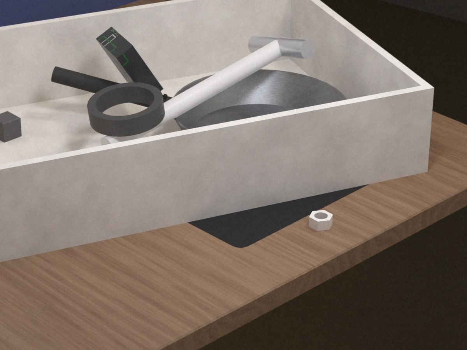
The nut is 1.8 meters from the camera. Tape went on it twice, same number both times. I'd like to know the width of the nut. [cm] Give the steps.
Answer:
Depth = 180.0 cm (given)
Opposite edges: (309, 220), (332, 220)
Apparent size = 332 - 309 = 23 px
Focal length: about 1520 px
Physical size = depth * apparent size / focal length = 180.0 * 23 / 1520 = 2.7 cm
